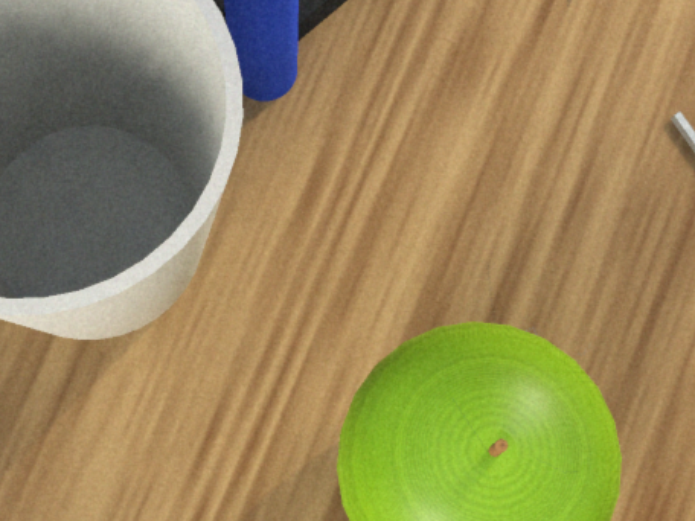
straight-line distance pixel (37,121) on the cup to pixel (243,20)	6 centimetres
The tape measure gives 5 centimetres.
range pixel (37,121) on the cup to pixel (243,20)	5 centimetres
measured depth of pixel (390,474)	25 centimetres
